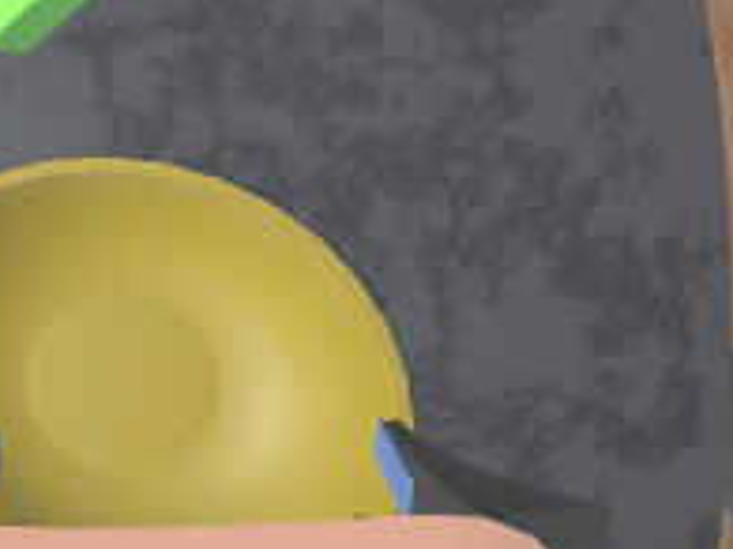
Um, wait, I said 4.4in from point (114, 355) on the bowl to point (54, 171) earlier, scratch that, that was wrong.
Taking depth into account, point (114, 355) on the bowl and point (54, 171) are 3.2in apart.
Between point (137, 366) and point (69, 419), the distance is 1.1in.
